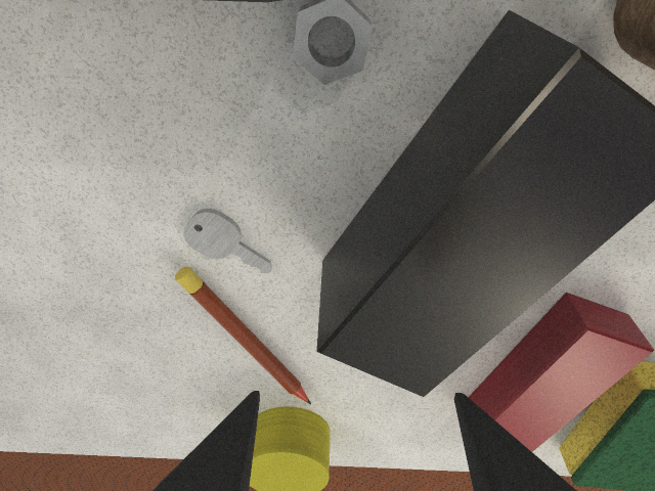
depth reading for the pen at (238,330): 25.1 cm
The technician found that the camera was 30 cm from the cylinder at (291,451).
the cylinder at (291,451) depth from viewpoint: 30 cm
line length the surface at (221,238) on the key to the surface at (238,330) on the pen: 6.3 cm
